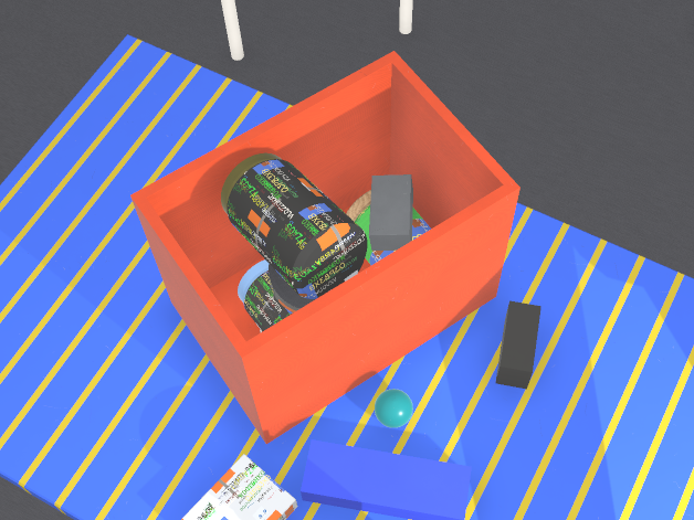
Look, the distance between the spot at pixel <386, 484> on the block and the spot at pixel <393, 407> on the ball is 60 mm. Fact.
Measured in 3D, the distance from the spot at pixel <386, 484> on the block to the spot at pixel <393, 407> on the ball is 60 mm.
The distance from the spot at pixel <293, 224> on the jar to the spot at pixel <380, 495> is 222 mm.
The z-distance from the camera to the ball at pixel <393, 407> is 808 mm.
